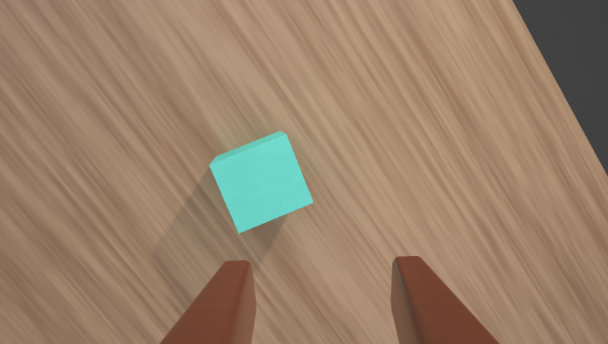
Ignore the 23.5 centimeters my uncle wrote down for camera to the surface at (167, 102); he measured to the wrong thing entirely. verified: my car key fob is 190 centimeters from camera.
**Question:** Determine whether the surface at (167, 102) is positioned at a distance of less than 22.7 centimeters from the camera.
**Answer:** No

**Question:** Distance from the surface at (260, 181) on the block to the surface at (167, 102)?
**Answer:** 9.4 centimeters

